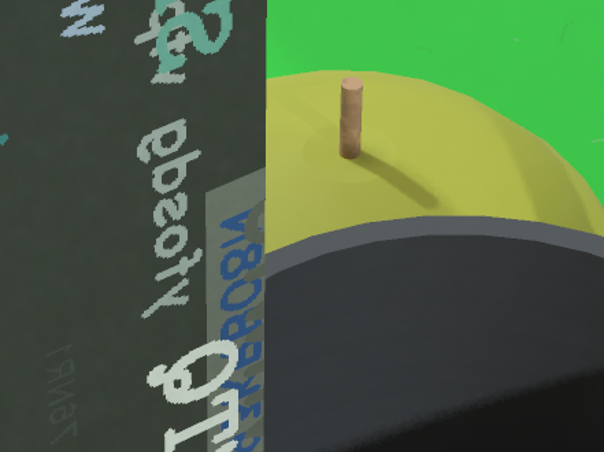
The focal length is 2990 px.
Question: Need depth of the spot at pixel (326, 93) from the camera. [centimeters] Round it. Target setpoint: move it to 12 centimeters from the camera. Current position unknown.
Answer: Approx. 36 centimeters

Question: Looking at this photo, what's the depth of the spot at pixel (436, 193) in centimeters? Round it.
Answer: Approx. 34 centimeters

